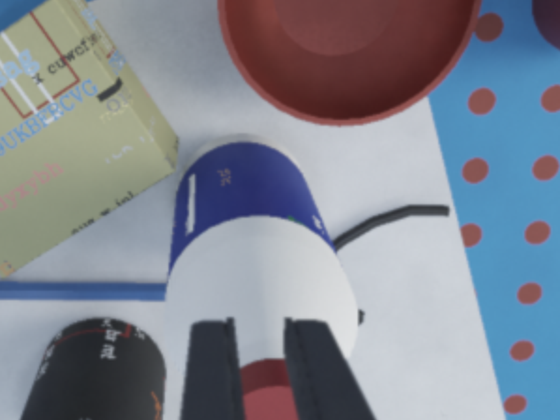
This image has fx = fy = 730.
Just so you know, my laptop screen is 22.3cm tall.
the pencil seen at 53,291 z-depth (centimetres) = 35.3
